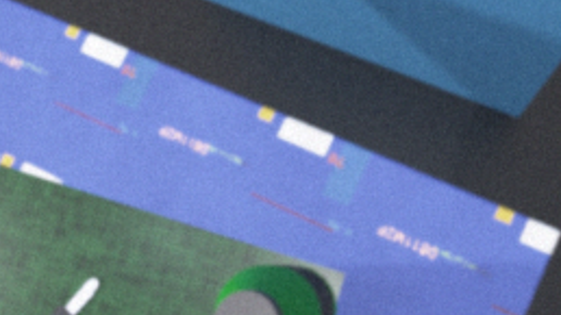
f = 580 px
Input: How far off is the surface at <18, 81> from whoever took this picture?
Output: roughly 448 mm
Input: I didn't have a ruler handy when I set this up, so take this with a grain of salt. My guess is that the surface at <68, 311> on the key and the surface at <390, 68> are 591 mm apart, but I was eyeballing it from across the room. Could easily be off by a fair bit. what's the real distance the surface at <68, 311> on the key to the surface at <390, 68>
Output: roughly 990 mm
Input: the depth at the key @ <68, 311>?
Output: roughly 401 mm
